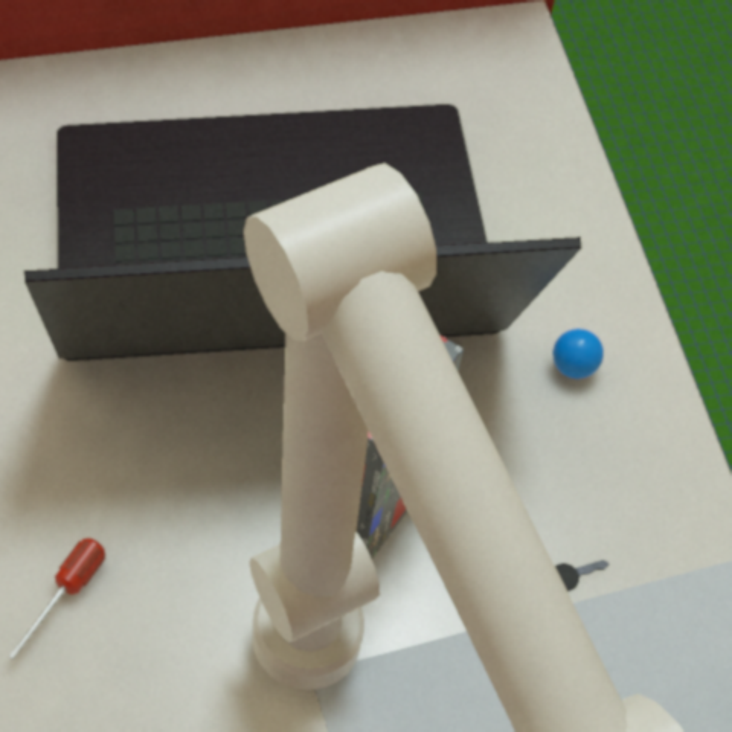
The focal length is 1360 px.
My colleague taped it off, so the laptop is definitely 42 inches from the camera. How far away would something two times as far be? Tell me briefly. It works out to 84 inches.
